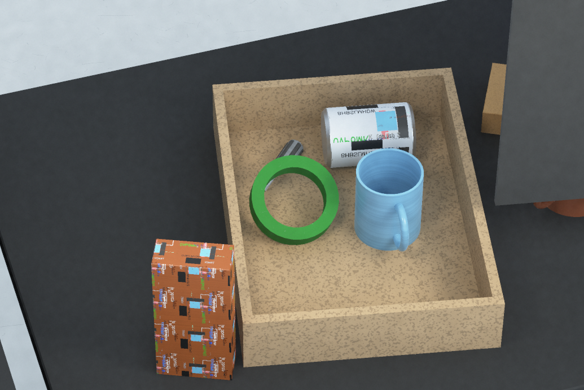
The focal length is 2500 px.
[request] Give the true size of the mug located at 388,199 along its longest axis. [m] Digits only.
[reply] 0.12
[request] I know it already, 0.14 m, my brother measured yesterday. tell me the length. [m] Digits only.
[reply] 0.14
